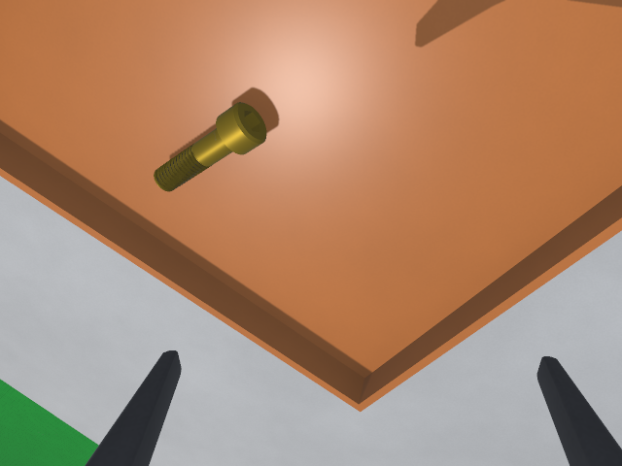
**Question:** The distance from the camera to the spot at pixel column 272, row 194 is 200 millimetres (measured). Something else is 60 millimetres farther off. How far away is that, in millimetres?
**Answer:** 260 millimetres

